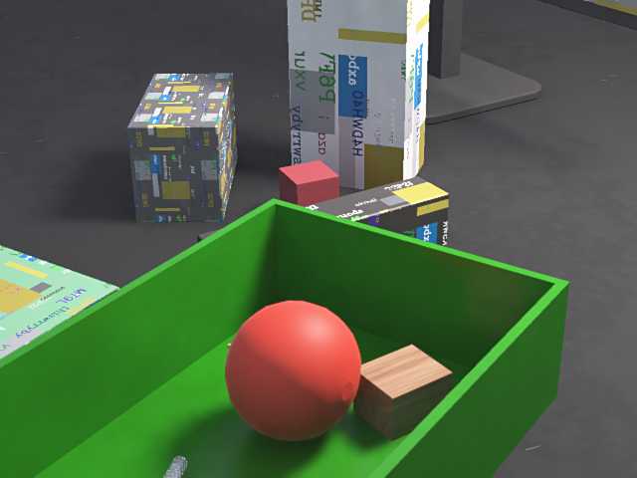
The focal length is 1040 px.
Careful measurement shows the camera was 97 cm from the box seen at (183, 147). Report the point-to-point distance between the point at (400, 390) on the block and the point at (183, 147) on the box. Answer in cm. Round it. It comes to 38 cm.
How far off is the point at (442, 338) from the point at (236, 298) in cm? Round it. Straight line: 16 cm.
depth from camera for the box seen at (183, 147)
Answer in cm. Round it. That's 97 cm.
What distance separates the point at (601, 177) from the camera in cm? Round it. 109 cm.
